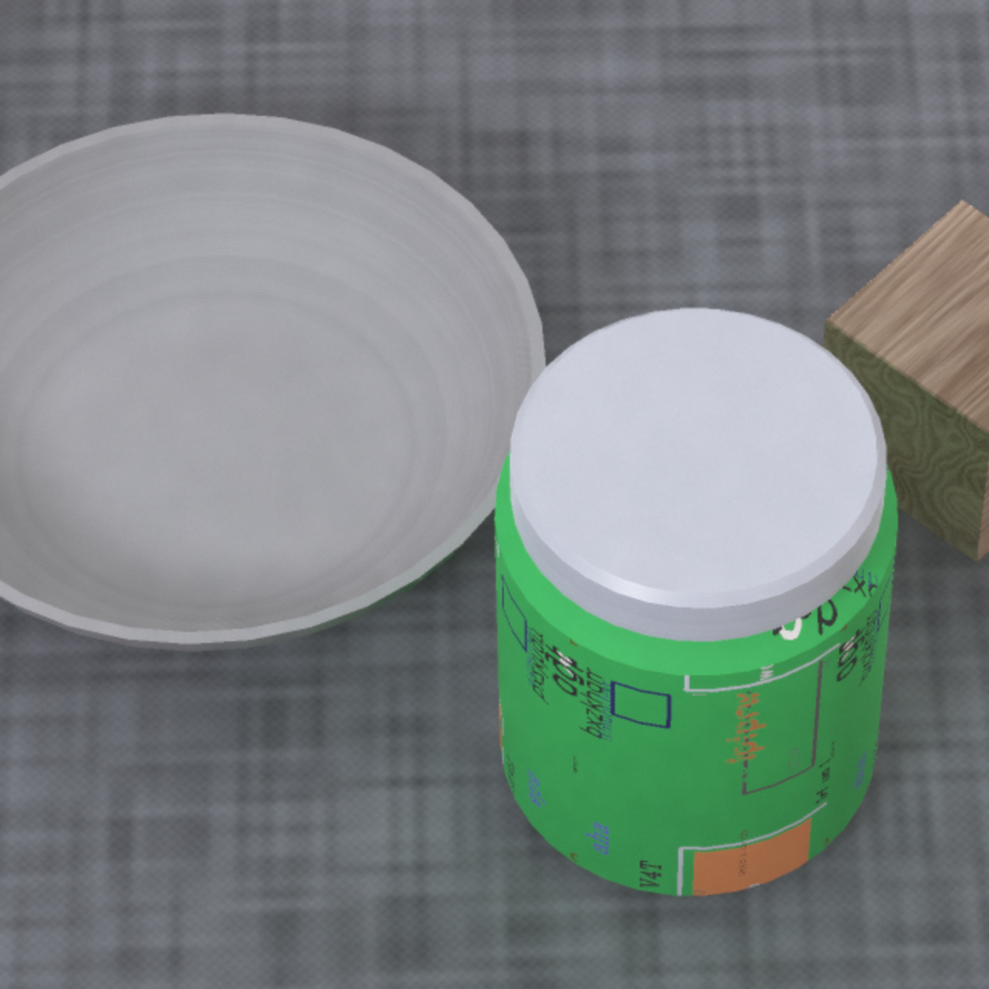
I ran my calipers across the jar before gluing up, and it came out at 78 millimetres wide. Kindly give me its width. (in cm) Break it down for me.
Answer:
Actual size ~ 7.8 cm (from the question)
So the width is 7.8 cm.
